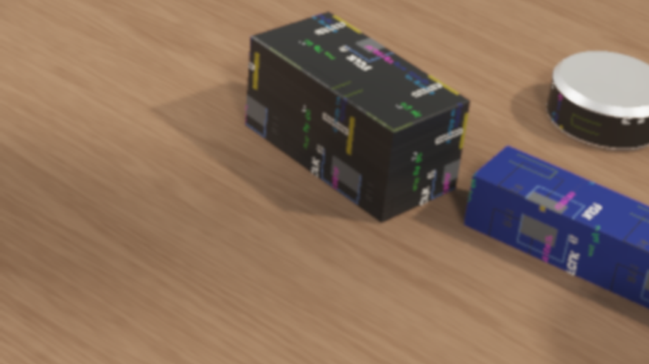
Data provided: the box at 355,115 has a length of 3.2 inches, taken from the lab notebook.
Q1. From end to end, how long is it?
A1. 3.2 inches.

